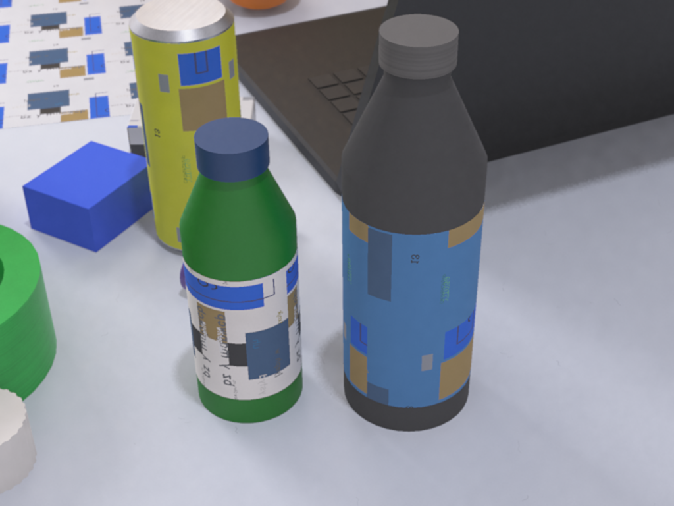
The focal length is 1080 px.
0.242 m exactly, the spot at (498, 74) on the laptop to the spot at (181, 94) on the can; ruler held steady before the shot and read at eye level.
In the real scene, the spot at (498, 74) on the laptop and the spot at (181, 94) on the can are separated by 0.242 m, point to point.
